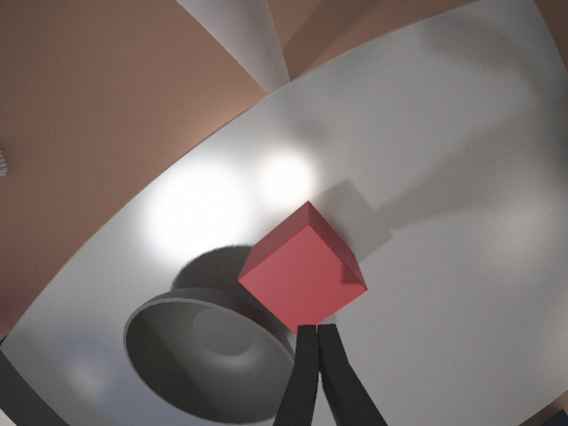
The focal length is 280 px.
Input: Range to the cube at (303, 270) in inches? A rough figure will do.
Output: 6 in
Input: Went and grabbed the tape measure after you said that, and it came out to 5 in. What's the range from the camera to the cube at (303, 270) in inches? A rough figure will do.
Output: 5 in
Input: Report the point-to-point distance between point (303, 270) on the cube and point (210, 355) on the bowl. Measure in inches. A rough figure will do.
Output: 5 in
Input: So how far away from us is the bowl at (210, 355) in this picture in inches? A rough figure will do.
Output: 8 in
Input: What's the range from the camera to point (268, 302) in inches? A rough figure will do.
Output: 5 in
